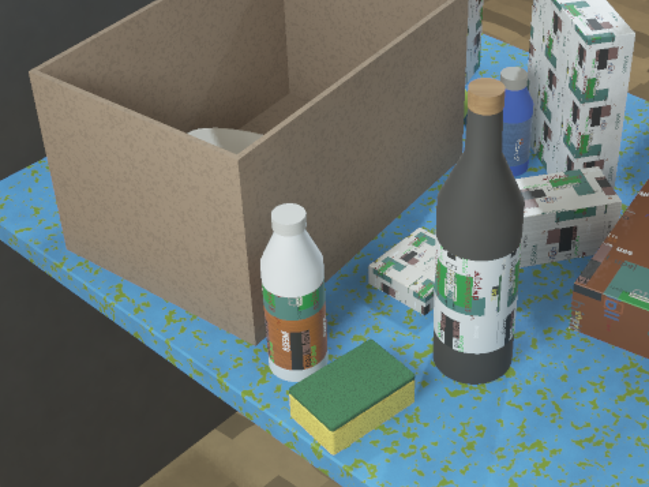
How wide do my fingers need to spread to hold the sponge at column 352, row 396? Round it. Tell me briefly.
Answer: Roughly 7 centimetres.
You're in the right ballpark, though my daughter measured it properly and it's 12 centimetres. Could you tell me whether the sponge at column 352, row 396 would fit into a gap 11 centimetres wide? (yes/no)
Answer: No.
